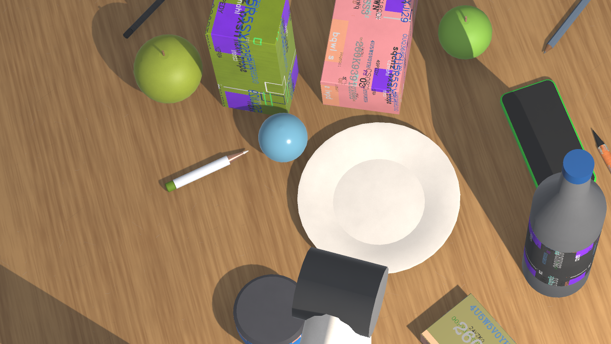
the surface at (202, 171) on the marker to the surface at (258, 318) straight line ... 0.7 feet
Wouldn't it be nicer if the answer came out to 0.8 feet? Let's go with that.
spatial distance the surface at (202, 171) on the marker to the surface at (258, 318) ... 0.7 feet
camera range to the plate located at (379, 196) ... 6.6 feet
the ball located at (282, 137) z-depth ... 6.5 feet
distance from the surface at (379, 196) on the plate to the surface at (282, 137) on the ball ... 0.4 feet
